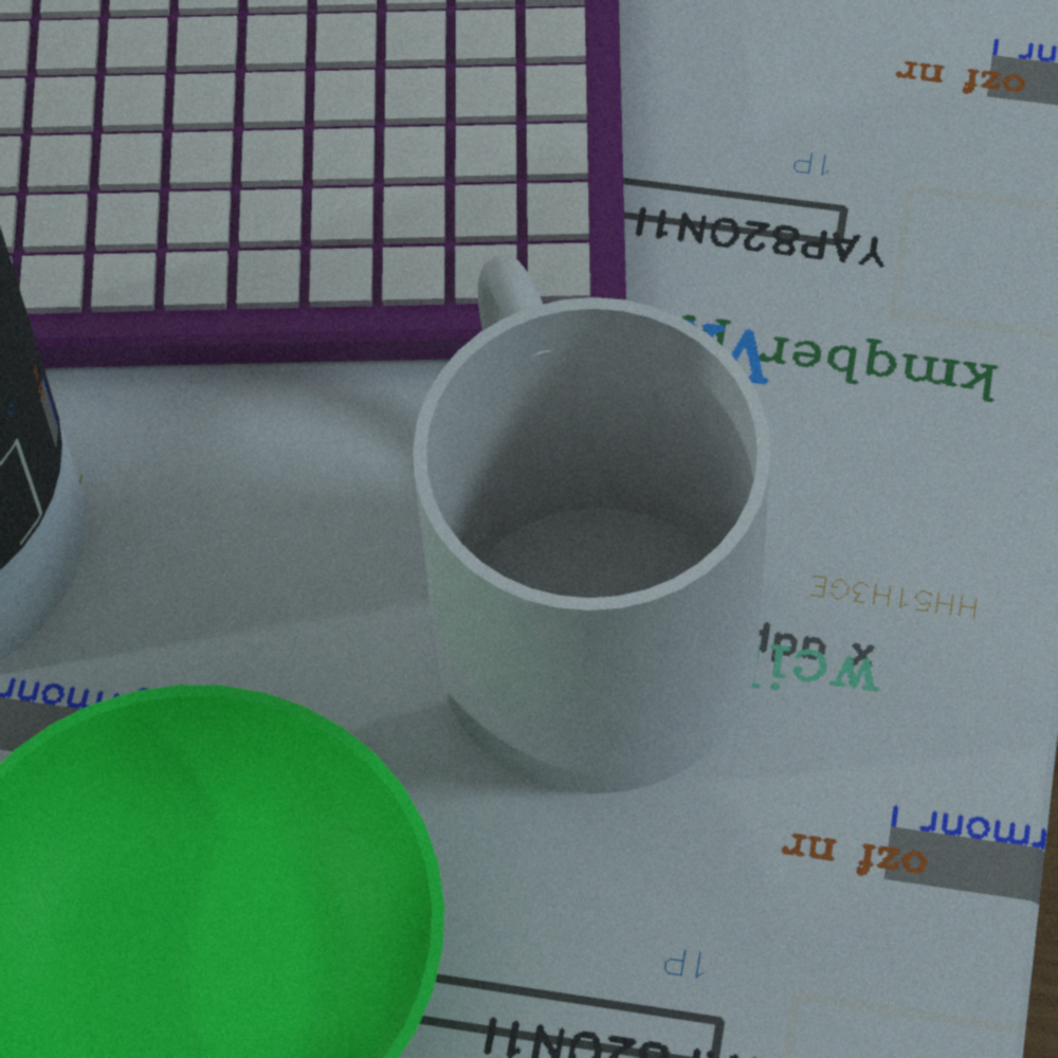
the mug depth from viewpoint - 34 inches
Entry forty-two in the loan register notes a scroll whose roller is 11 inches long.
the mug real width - 3 inches
